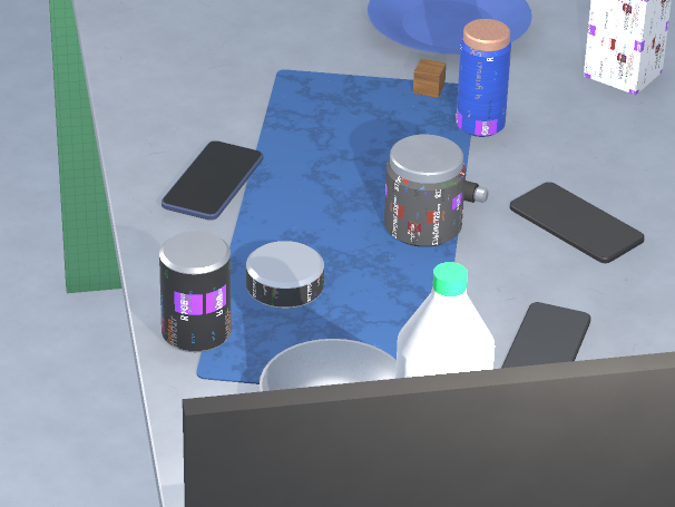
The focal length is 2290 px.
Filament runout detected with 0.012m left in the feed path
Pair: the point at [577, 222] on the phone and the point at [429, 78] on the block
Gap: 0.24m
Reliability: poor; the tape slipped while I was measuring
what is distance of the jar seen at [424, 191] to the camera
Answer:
Around 2.52m.
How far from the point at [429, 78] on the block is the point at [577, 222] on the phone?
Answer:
My estimate is 0.32m.
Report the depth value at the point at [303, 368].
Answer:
It's 2.37m away.
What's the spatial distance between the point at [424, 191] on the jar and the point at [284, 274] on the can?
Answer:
They're about 0.19m apart.
